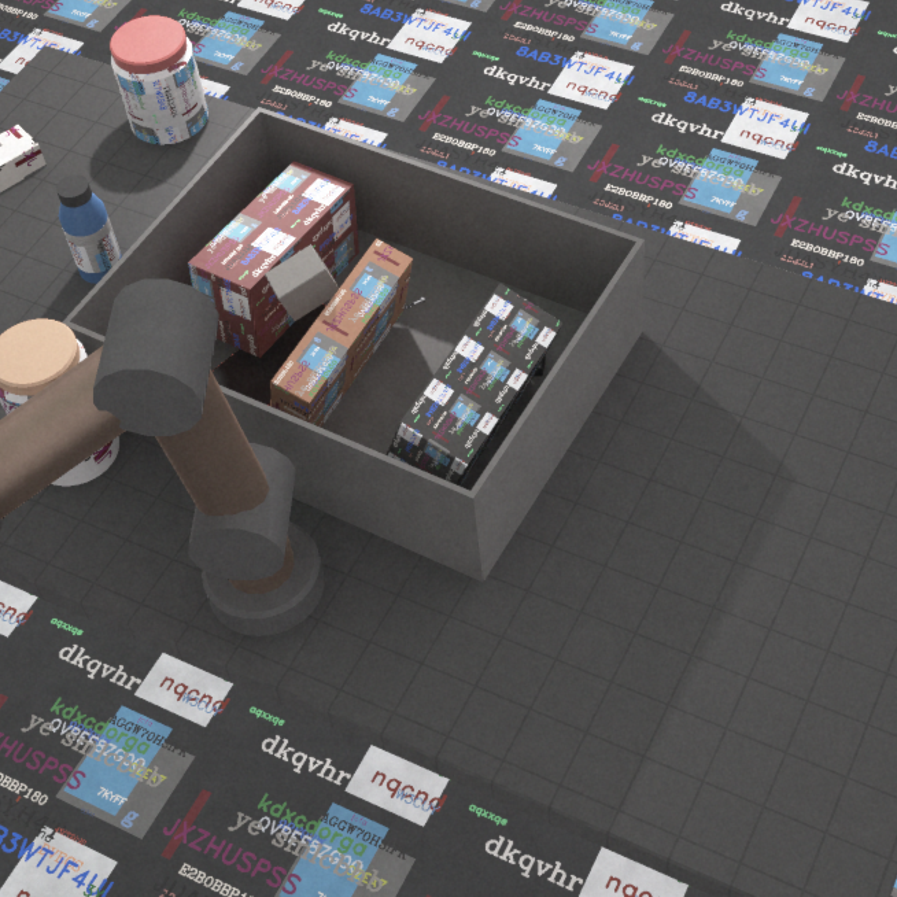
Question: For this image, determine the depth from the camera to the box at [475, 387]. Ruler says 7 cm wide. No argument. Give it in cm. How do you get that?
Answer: True size ≈ 7.0 cm (your figure)
Edges: (441, 366), (509, 412)
Size in the image = √((509 − 441)² + (412 − 366)²) = 82 px
Focal length ≈ 1600 px
Depth = focal length × true size / size in the image = 1600 × 7.0 / 82 = 136.6 cm
